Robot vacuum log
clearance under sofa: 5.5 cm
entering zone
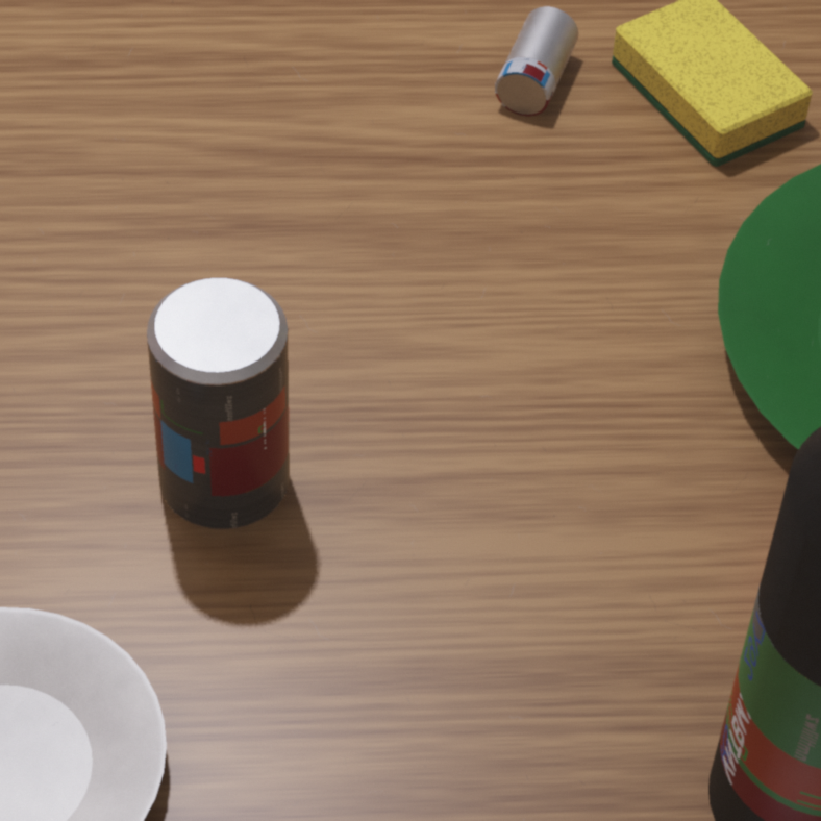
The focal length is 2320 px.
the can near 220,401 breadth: 6.4 cm
